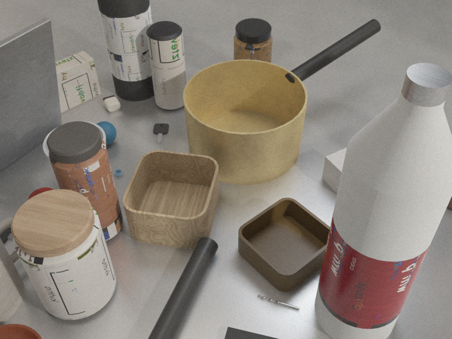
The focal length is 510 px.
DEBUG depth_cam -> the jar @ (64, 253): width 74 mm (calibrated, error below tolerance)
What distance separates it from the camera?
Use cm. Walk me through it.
Actual span ≈ 7.4 cm (from the question)
Endpoints: (27, 273), (103, 235)
Span in pixels = √((103 − 27)² + (273 − 235)²) = 85 px
Depth = focal length × actual span ÷ span in pixels = 510 × 7.4 ÷ 85 = 44.4 cm
